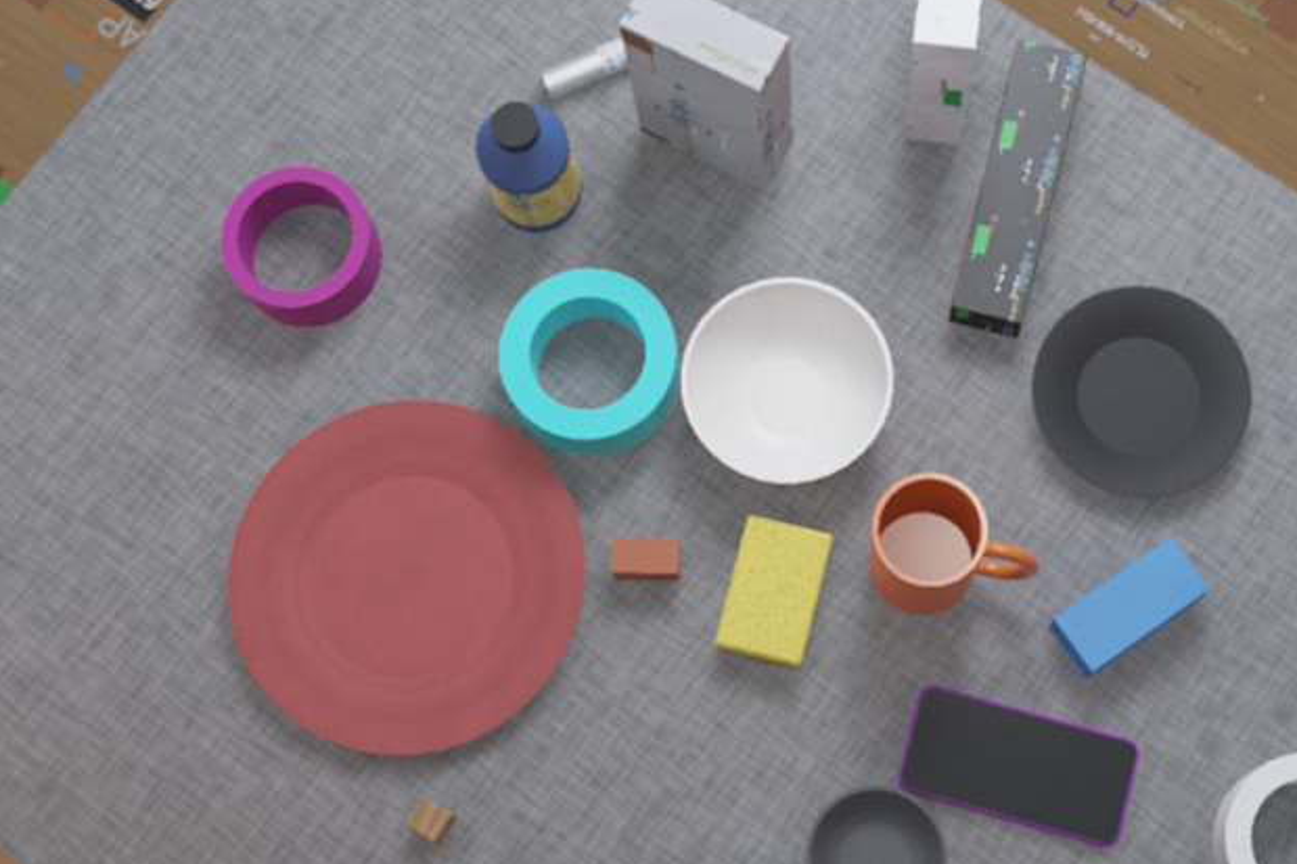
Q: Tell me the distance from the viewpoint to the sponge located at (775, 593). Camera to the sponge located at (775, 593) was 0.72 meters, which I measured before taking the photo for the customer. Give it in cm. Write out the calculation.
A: Distance ≈ 72.0 cm (from the question)
No estimate is needed, so the answer is 72.0 cm.
